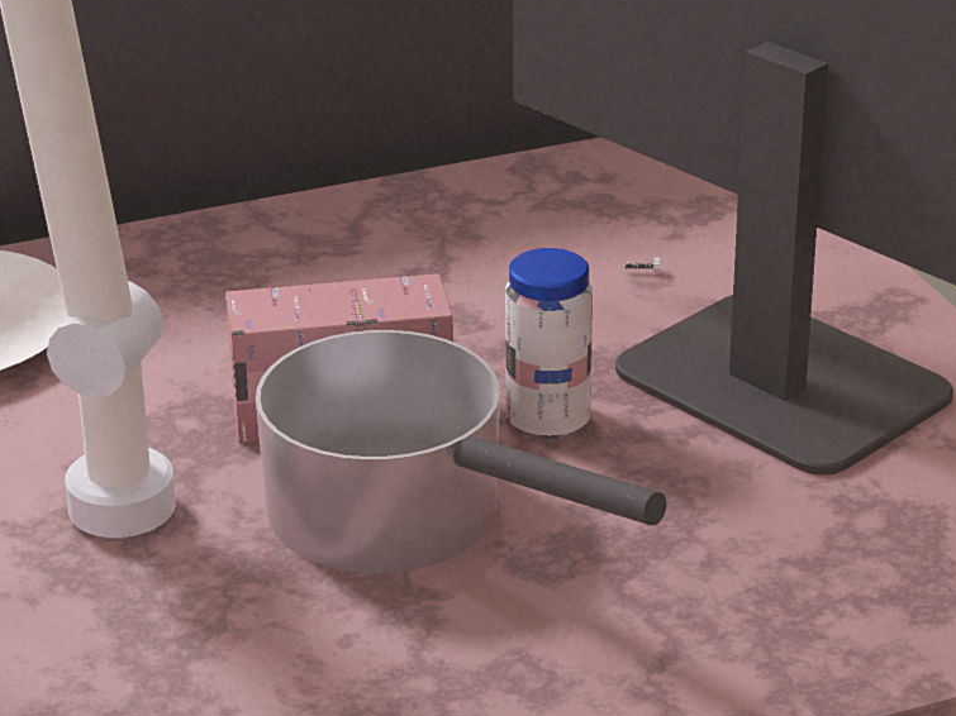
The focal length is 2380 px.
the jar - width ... 0.06 m.
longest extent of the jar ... 0.14 m.
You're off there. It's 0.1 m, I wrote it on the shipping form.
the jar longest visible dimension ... 0.1 m.
